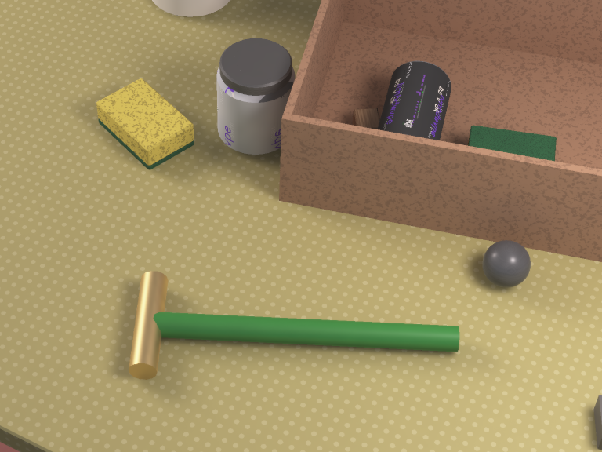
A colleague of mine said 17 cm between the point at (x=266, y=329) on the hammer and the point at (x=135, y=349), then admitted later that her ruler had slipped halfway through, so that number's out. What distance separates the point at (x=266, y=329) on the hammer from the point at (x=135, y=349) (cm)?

12

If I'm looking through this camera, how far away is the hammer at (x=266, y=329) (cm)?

127

